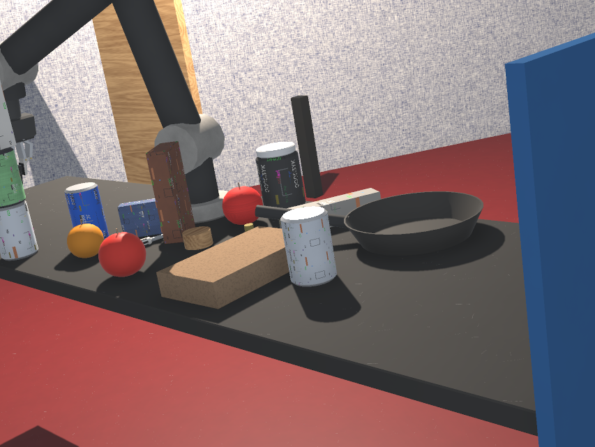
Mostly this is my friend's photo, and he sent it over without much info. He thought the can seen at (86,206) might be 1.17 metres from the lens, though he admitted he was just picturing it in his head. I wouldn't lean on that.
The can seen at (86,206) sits 1.73 metres from the camera.
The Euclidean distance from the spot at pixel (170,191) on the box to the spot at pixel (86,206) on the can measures 0.19 metres.
